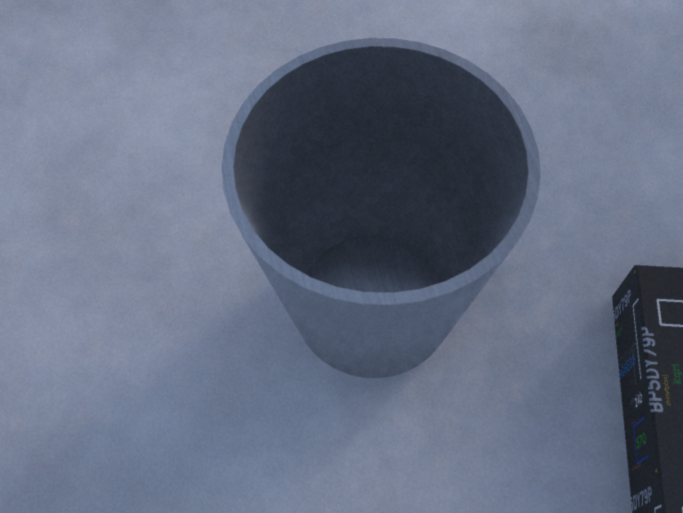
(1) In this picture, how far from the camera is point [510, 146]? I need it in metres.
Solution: about 0.206 m
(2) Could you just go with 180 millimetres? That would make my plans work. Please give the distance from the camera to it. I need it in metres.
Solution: about 0.206 m
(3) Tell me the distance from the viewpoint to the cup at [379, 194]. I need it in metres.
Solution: about 0.264 m
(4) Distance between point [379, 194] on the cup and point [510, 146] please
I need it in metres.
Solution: about 0.067 m
